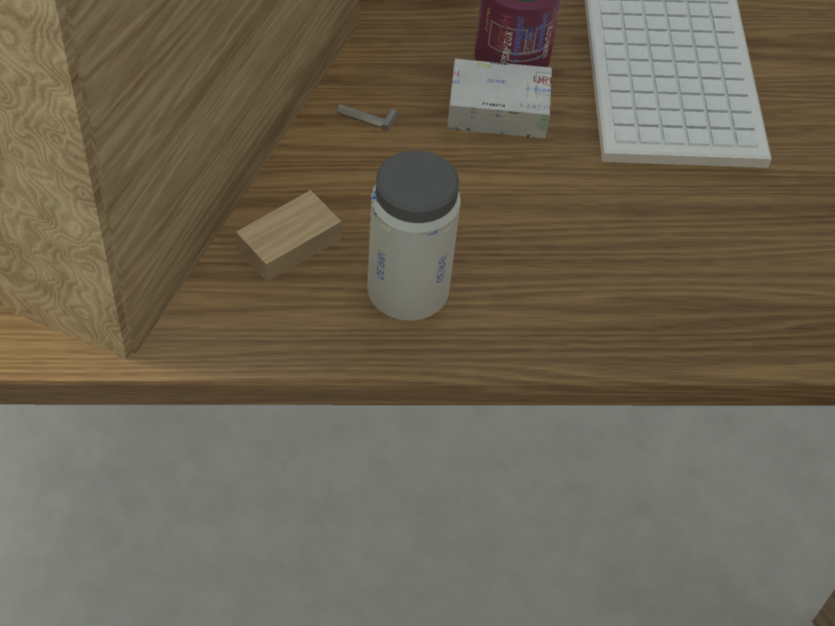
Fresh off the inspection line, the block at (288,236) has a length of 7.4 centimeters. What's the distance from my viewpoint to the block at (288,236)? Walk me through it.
Physical span ≈ 7.4 cm (from the question)
Edge pixels: (246, 259), (330, 211)
Apparent span = √((330 − 246)² + (259 − 211)²) = 97 px
Focal length ≈ 1330 px
Depth = focal length × physical span / apparent span = 1330 × 7.4 / 97 = 101.5 cm
